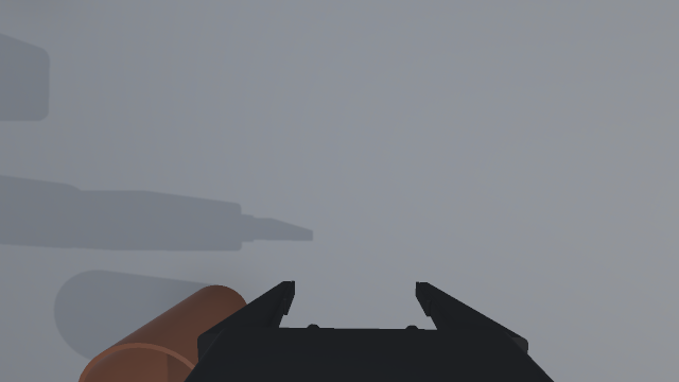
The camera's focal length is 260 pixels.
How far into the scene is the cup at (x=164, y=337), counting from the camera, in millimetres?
153 millimetres
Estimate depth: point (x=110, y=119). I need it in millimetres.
216 millimetres
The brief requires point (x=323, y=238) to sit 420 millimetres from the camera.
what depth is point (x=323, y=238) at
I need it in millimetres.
227 millimetres
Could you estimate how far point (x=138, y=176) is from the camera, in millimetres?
222 millimetres
